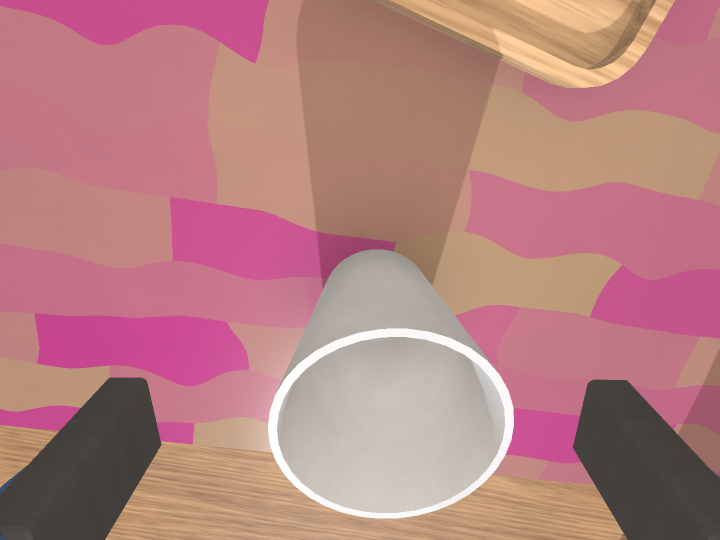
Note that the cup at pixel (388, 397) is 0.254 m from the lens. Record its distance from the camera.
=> 0.254 m
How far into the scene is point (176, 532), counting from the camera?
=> 0.381 m
